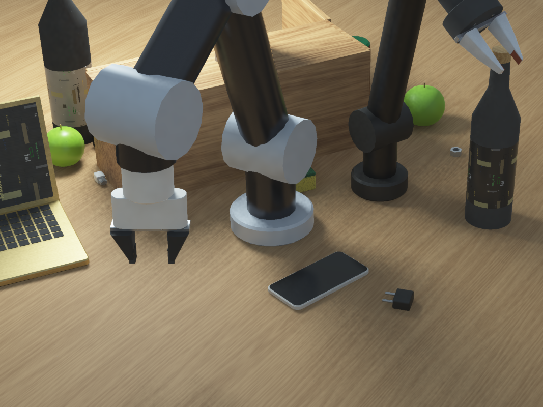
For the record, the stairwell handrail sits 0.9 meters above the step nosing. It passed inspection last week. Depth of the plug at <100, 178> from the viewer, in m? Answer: about 1.98 meters
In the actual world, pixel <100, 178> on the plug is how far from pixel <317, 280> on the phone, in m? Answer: about 0.5 meters
